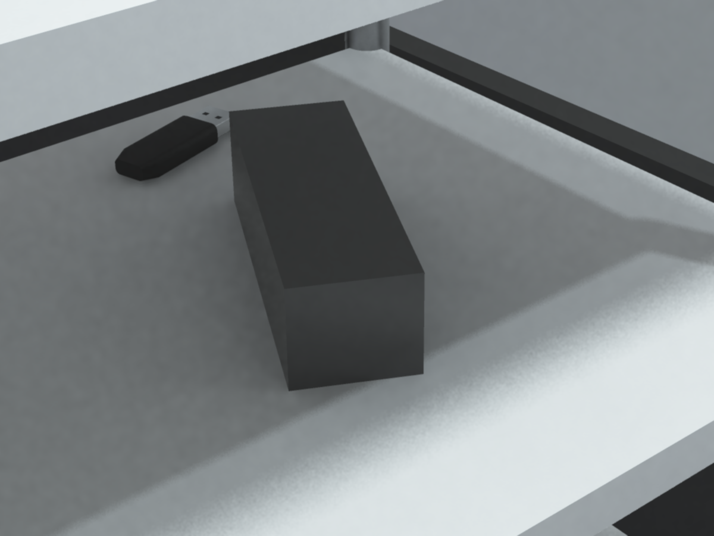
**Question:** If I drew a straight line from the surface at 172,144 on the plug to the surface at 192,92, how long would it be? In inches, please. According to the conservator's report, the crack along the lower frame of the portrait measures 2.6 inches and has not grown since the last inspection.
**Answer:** 26.4 inches

